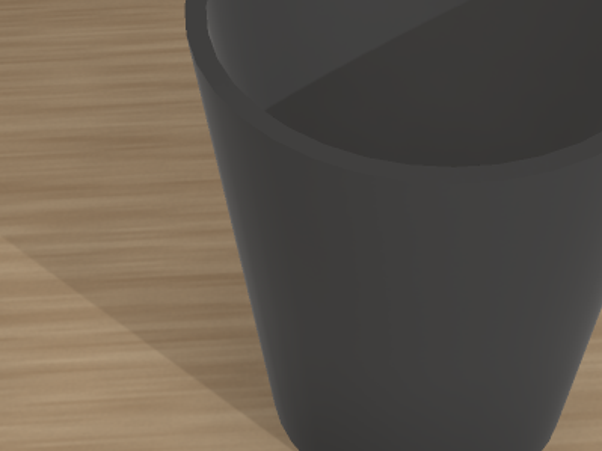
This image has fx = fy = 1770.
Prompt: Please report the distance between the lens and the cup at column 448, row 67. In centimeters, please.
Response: 29

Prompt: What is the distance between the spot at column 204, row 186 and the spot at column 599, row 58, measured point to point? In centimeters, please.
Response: 9.5

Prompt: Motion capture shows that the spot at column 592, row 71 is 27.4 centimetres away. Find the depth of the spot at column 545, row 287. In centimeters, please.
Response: 24.5

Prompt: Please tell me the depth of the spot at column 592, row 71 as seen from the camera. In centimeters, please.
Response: 27.4

